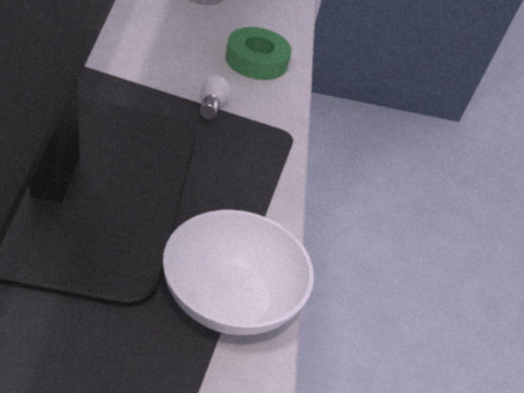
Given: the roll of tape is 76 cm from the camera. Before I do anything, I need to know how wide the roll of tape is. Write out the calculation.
Distance ~ 76.0 cm (from the question)
Edge pixels: (226, 47), (289, 59)
Span in pixels = sqrt((289 - 226)**2 + (59 - 47)**2) = 64 px
Focal length ~ 660 px
Physical span = distance * span in pixels / focal length = 76.0 * 64 / 660 = 7.4 cm
